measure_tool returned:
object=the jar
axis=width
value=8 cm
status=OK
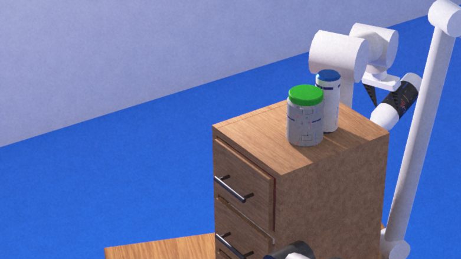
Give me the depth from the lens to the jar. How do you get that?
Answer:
Physical span = 8.0 cm (your figure)
Edge pixels: (286, 115), (323, 116)
Span in the image = √((323 − 286)² + (116 − 115)²) = 37 px
Focal length ≈ 980 px
Distance = focal length × physical span / span in the image = 980 × 8.0 / 37 = 211.9 cm
